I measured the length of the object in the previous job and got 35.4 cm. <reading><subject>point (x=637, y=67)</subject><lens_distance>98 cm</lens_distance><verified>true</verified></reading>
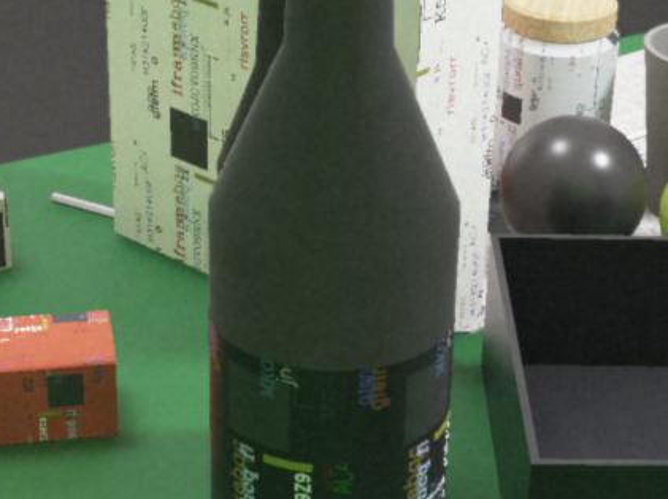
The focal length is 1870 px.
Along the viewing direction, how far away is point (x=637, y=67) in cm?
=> 98 cm
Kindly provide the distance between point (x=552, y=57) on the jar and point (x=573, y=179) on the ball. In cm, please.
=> 7.2 cm
